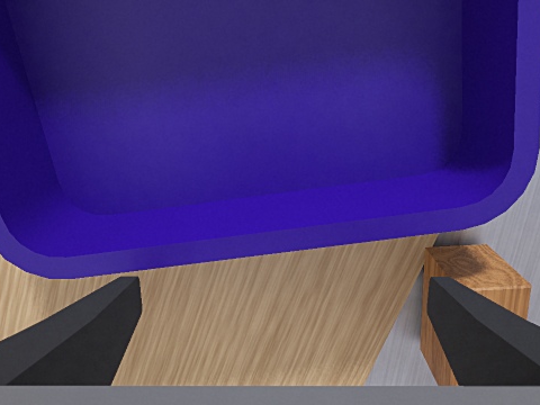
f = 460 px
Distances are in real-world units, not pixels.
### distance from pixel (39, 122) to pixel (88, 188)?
27 mm

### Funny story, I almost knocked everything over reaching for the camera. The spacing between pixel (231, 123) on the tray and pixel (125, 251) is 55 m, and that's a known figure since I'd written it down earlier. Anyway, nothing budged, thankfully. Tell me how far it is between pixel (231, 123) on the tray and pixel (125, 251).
That 55 m doesn't fit this picture. I'd estimate 55 mm.

